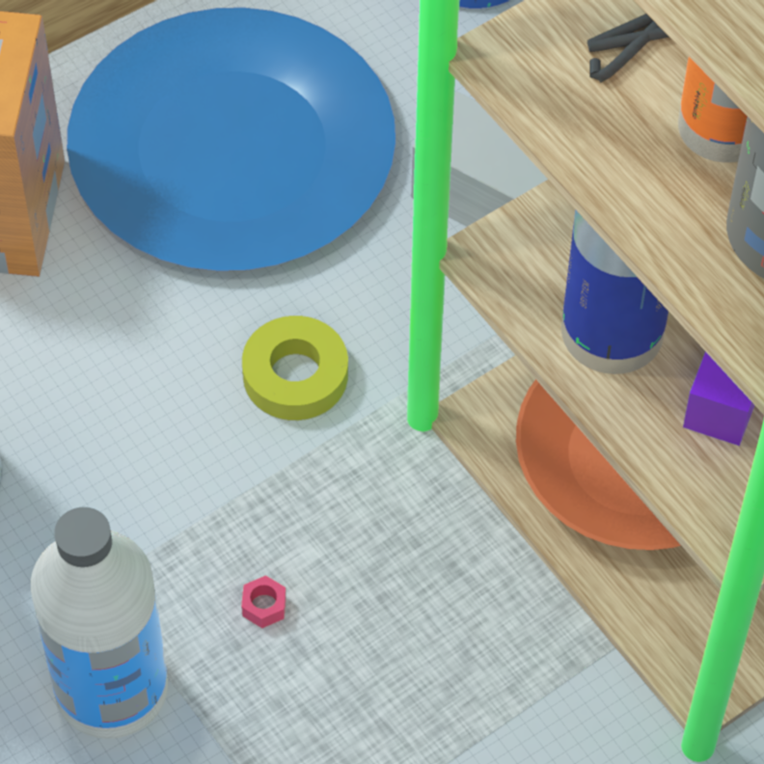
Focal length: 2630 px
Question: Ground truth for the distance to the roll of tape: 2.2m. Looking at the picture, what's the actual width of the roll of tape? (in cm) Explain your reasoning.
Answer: Distance from the camera = 220.0 cm (given)
Edges: (242, 368), (347, 368)
Size in the image = 347 - 242 = 105 px
True size = distance from the camera * size in the image / focal length = 220.0 * 105 / 2630 = 8.8 cm
